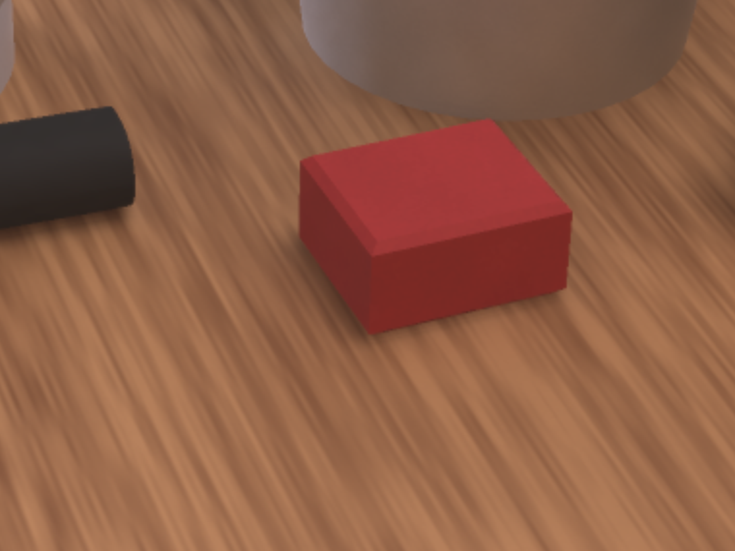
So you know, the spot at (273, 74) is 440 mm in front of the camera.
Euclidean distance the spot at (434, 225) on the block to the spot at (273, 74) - 72 mm
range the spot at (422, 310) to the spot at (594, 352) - 25 mm
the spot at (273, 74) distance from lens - 440 mm
